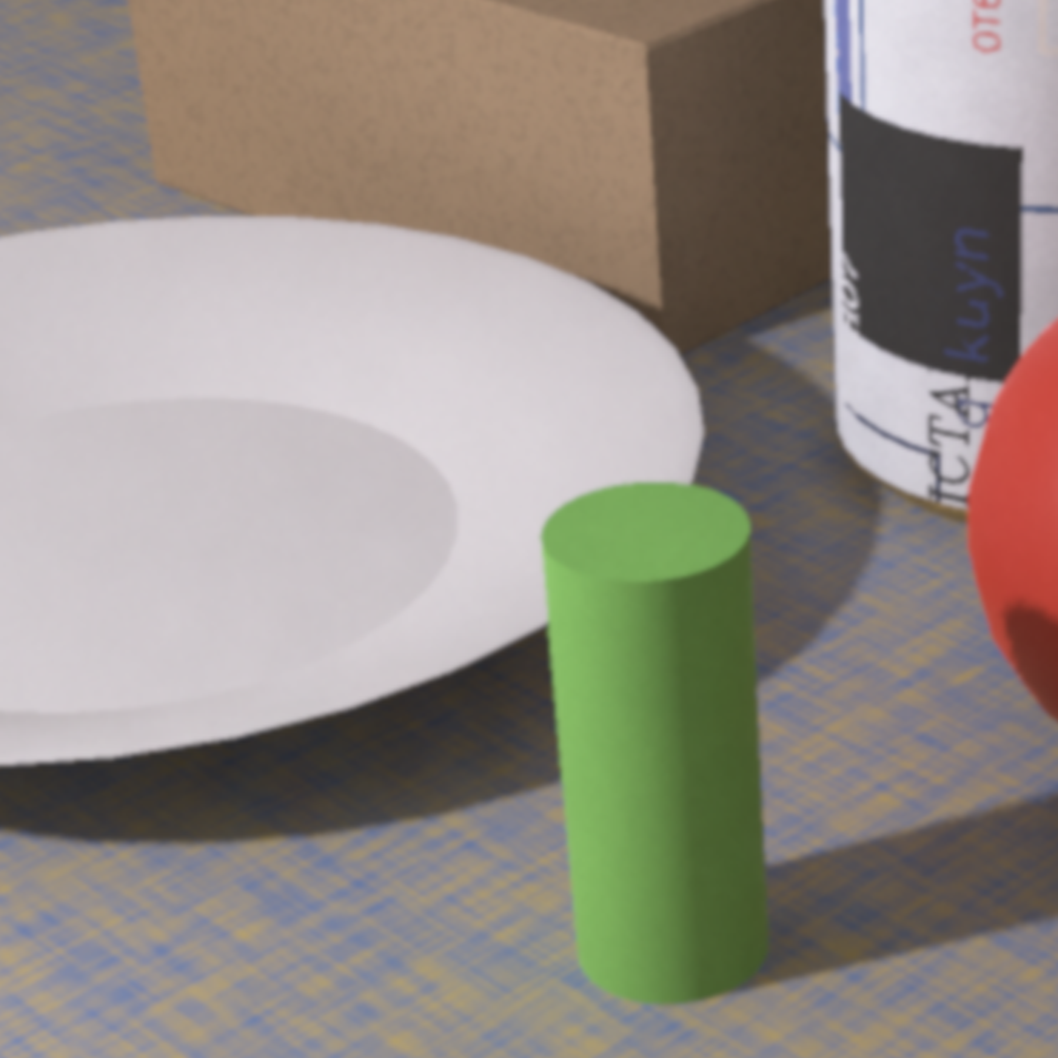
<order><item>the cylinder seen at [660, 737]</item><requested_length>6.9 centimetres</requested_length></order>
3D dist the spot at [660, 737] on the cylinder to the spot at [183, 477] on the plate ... 15.4 centimetres.
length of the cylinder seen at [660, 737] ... 6 centimetres.
